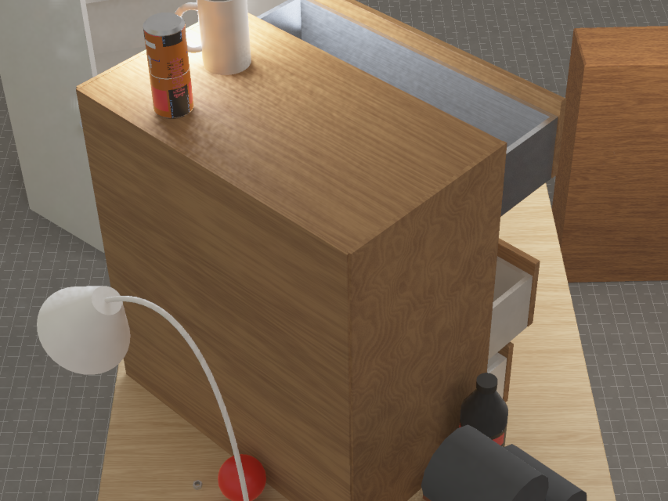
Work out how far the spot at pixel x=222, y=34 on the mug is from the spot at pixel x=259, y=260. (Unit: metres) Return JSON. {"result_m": 0.32}
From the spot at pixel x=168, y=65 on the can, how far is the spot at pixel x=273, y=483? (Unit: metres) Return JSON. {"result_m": 0.67}
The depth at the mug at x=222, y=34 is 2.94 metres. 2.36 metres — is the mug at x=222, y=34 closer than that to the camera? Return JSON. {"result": false}
